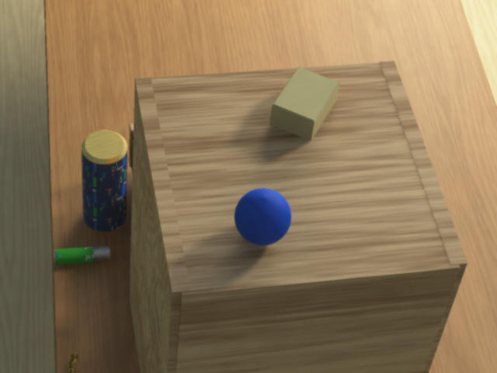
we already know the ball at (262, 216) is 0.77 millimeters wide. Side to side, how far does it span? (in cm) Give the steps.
0.77 millimeters can't be right, so I'll go by the picture.
Distance ≈ 108.1 cm
Opposite edges: (242, 196), (282, 236)
Apparent span = √((282 − 242)² + (236 − 196)²) = 57 px
Focal length ≈ 1270 px
Physical span = distance × apparent span ÷ focal length = 108.1 × 57 ÷ 1270 = 4.9 cm
